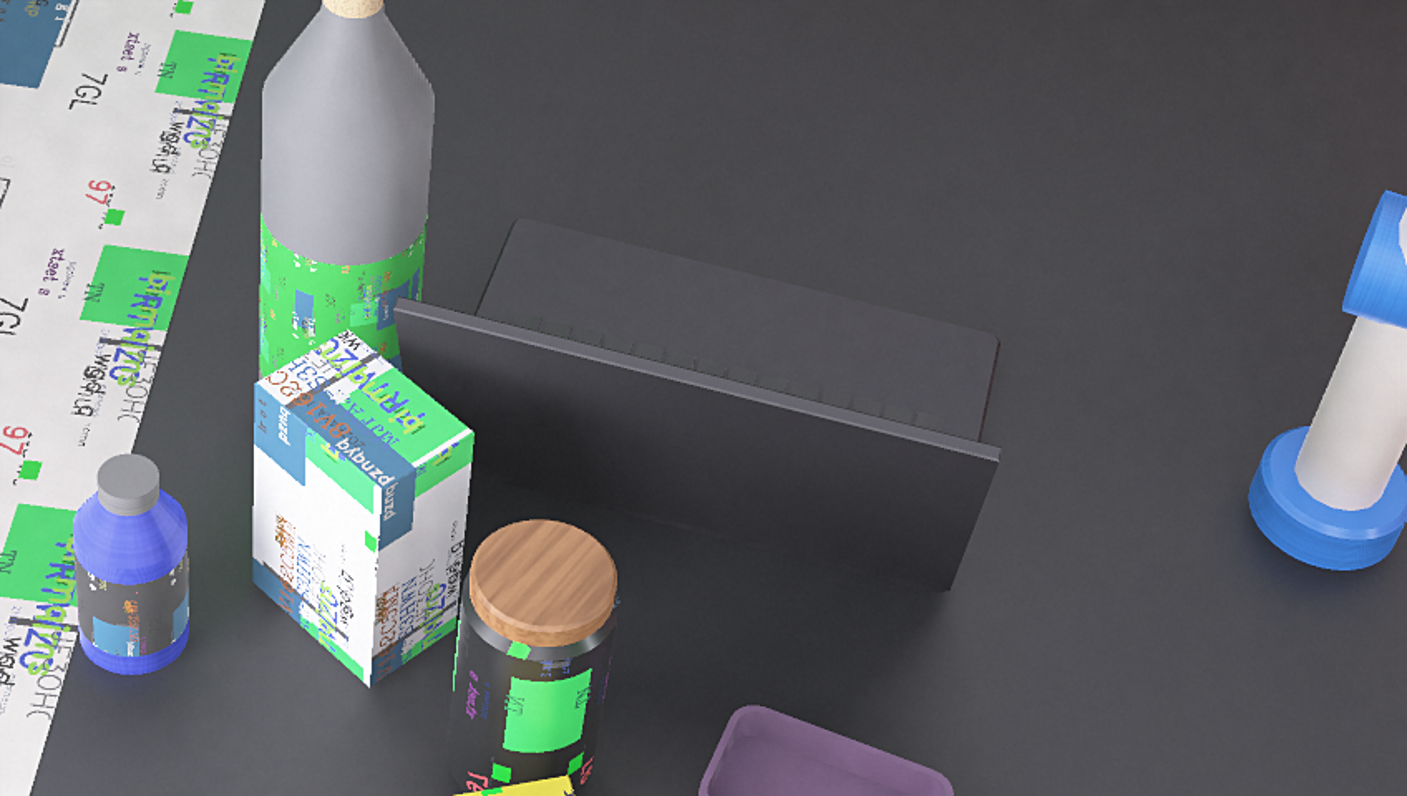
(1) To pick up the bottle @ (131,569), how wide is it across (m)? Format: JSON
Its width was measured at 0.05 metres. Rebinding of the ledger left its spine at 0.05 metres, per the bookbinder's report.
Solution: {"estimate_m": 0.05}
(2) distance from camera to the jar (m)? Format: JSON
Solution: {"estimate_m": 1.13}
